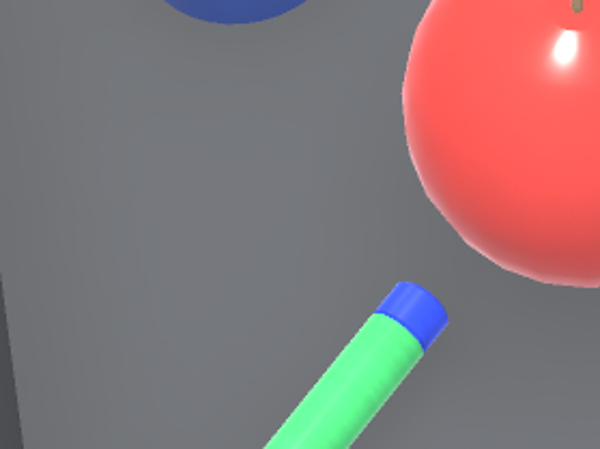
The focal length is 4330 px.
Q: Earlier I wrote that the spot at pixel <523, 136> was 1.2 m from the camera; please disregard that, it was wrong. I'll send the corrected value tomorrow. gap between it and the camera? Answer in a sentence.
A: Its depth is about 0.92 m.
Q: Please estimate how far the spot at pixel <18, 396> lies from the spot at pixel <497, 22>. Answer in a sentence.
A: It's about 0.145 m.
